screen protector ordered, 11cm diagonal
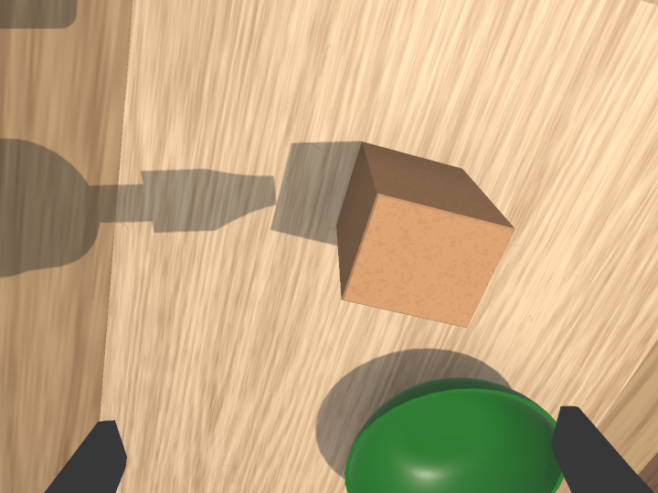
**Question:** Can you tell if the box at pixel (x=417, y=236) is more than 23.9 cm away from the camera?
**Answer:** no

